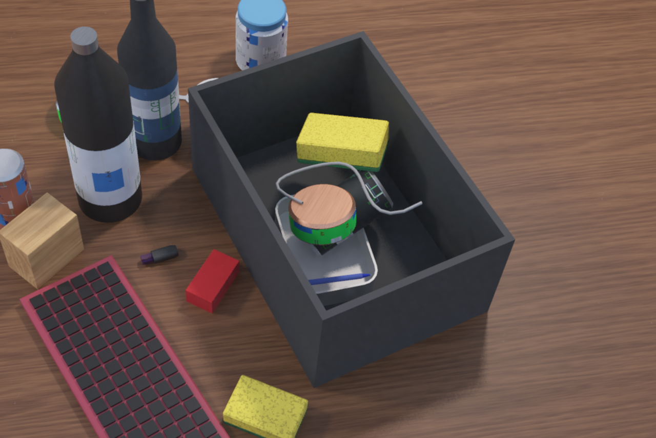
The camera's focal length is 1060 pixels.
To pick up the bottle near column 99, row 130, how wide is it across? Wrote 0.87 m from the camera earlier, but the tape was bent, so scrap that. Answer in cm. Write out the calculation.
Distance from the camera ≈ 131.2 cm
Endpoints: (63, 131), (132, 117)
Size in the image = √((132 − 63)² + (131 − 117)²) = 70 px
Actual size = distance from the camera × size in the image / focal length = 131.2 × 70 / 1060 = 8.7 cm
